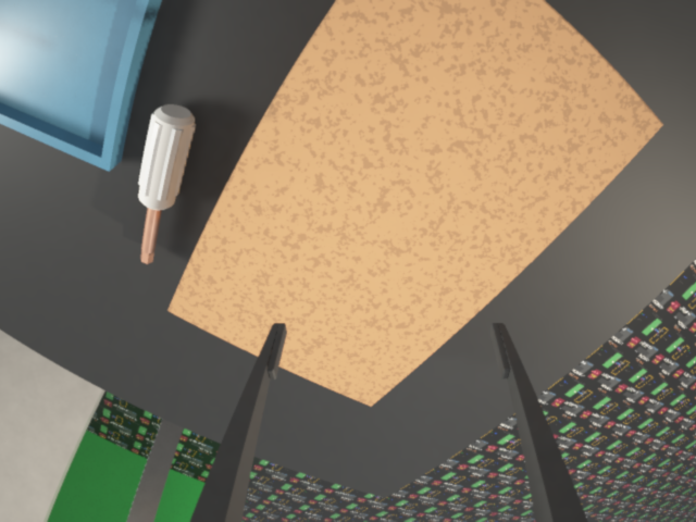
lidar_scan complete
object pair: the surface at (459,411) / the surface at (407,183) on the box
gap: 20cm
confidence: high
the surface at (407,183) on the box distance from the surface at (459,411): 20cm
